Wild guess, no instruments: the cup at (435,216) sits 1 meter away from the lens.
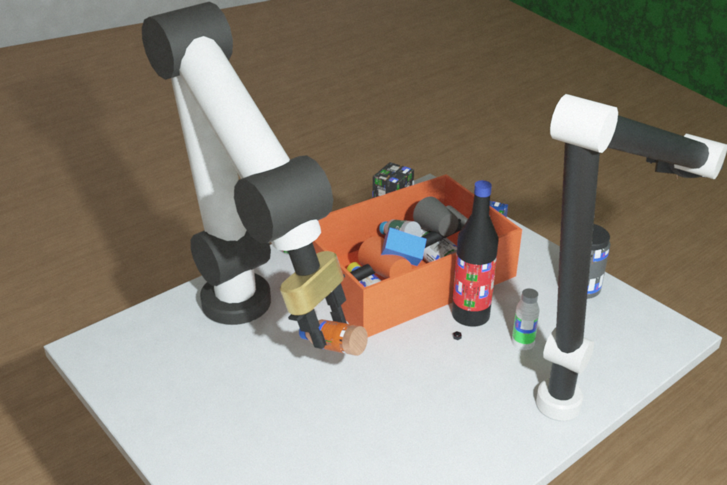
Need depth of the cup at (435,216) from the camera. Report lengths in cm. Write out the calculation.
Physical span ≈ 6.1 cm
Edges: (426, 228), (445, 206)
Span in the image = √((445 − 426)² + (228 − 206)²) = 29 px
Focal length ≈ 850 px
Depth = focal length × physical span ÷ span in the image = 850 × 6.1 ÷ 29 = 178.8 cm
